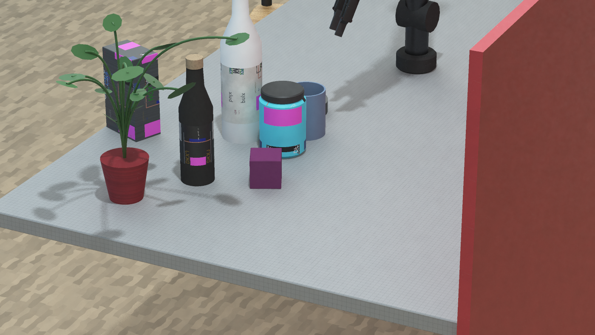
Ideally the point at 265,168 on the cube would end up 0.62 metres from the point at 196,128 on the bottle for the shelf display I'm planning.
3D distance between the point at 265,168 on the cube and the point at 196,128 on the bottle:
0.14 metres
